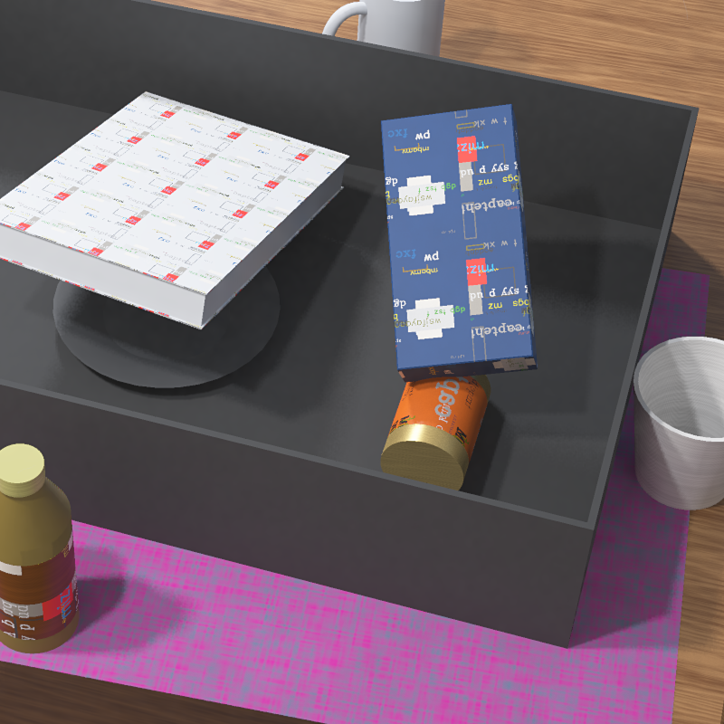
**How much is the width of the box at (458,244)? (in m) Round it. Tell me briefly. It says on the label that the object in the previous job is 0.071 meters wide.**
Just about 0.1 meters.

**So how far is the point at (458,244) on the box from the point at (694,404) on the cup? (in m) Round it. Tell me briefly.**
Roughly 0.2 meters in a straight line.

